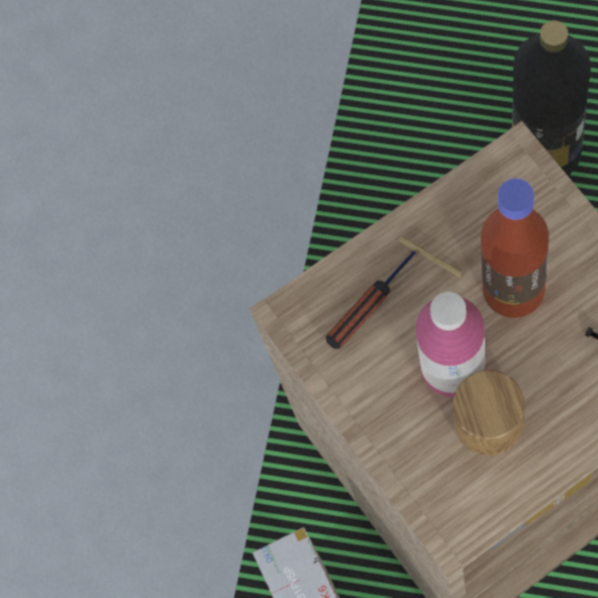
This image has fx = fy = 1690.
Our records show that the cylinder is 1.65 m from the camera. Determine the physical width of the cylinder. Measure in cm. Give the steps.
Depth: about 165.0 cm (as stated)
Edges: (454, 412), (523, 412)
Apparent size = 523 - 454 = 69 px
Actual size = depth * apparent size / focal length = 165.0 * 69 / 1690 = 6.7 cm
